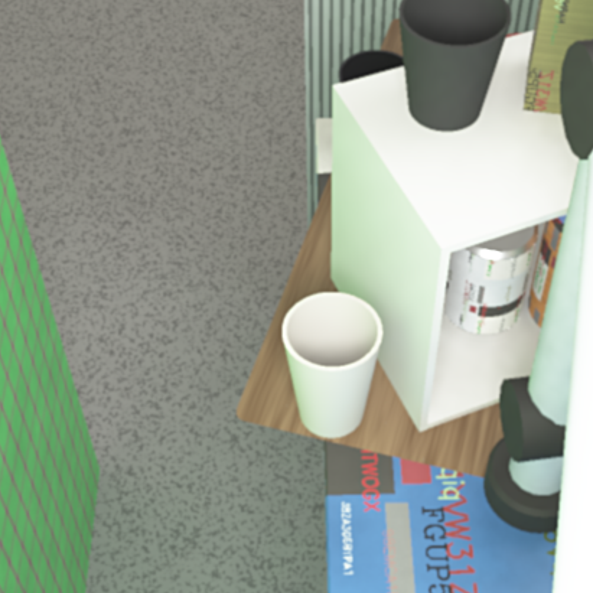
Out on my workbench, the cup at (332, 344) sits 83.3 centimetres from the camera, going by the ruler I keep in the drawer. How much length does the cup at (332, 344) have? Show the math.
Distance ~ 83.3 cm, as given
Endpoints: (332, 293), (332, 436)
Size in pixels = 436 - 293 = 143 px
Focal length ~ 1120 px
Physical size = distance * size in pixels / focal length = 83.3 * 143 / 1120 = 10.6 cm
